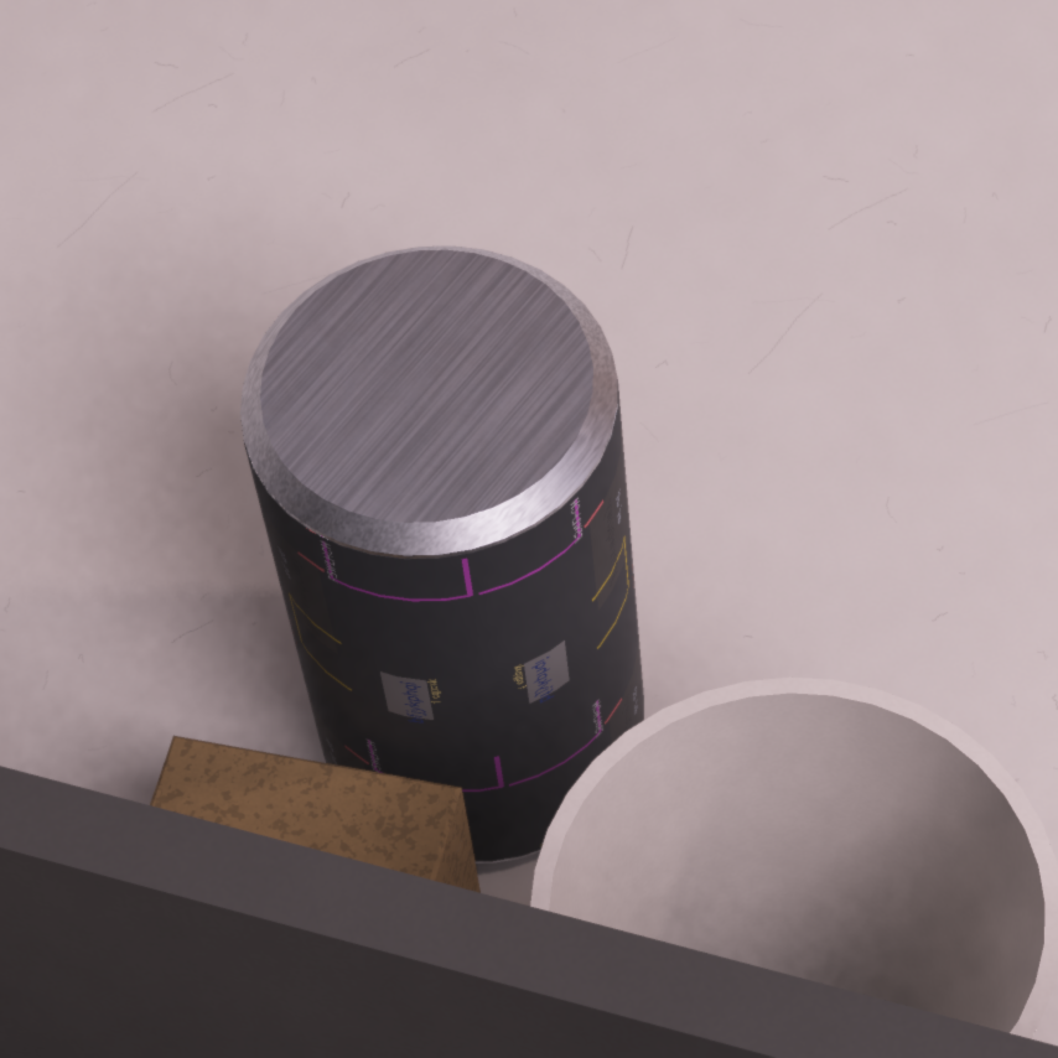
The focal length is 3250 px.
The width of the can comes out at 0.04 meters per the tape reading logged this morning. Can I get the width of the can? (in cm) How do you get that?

Real size ≈ 4.0 cm (from the question)
No estimate is needed, so the answer is 4.0 cm.
